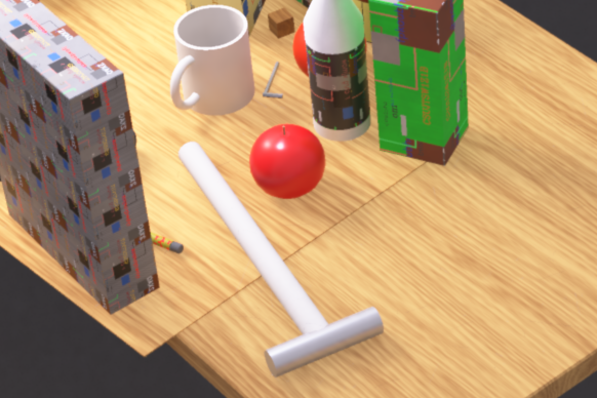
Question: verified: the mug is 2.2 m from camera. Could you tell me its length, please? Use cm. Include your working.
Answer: Depth = 220.0 cm (given)
Opposite edges: (212, 5), (212, 115)
Size in pixels = 115 - 5 = 110 px
Focal length ≈ 2140 px
Real size = depth · size in pixels / focal length = 220.0 · 110 / 2140 = 11.3 cm
